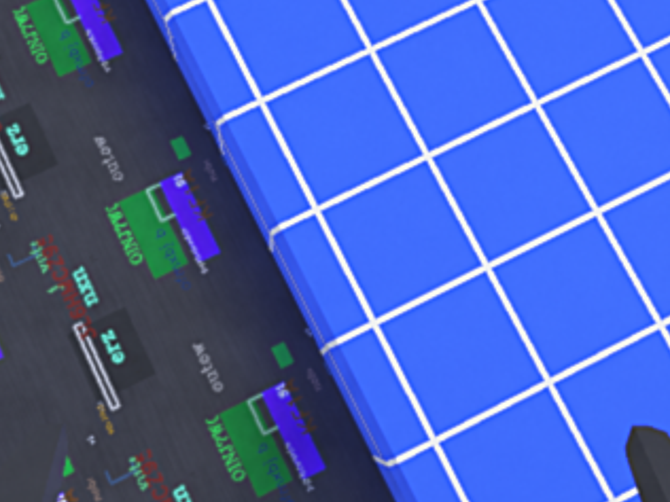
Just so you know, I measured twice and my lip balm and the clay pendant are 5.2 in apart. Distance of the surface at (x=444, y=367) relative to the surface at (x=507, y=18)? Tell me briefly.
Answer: Approximately 3.2 in.
